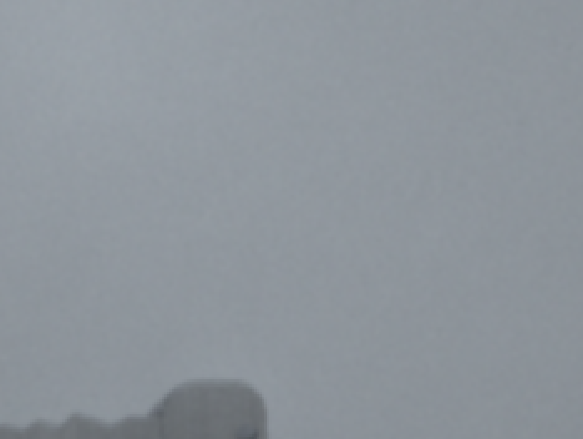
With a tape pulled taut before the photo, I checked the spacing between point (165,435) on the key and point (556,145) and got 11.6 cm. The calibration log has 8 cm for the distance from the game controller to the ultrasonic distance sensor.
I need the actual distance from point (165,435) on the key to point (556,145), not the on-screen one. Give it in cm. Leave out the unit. 11.6
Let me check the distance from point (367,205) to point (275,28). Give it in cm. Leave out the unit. 4.7
